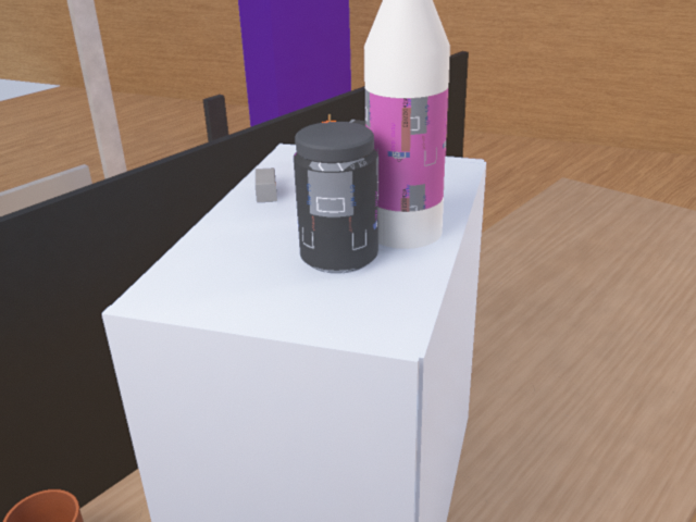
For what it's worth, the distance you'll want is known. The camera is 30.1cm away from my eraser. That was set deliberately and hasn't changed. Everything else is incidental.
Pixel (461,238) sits 70.8cm from the camera.
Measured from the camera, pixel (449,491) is 91.5cm away.
